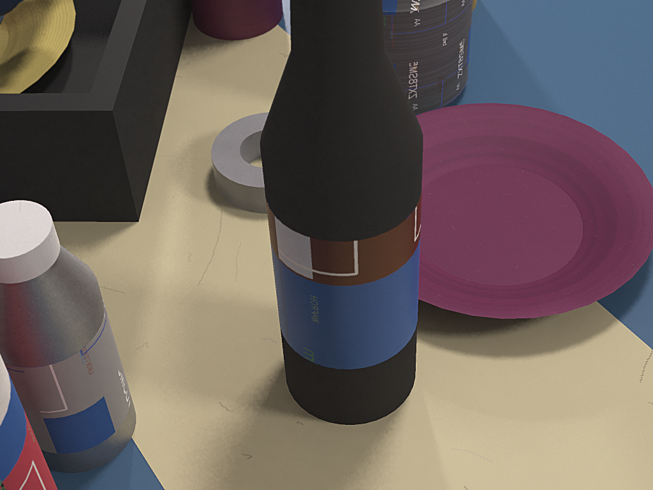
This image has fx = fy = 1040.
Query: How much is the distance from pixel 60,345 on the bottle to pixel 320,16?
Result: 16 cm.
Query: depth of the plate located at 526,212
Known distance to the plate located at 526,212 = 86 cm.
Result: 86 cm.
